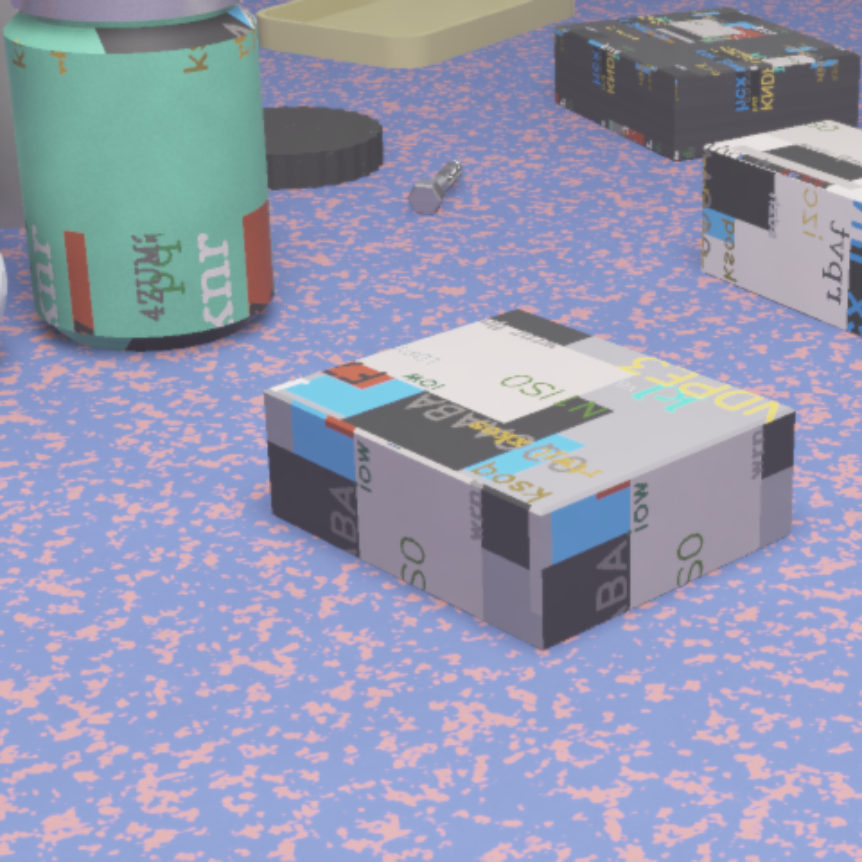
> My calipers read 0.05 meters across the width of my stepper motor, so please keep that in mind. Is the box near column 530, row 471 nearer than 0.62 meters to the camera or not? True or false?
true
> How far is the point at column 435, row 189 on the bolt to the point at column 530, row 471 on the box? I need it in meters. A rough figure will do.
around 0.25 meters
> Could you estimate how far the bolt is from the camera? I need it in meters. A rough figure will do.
around 0.63 meters
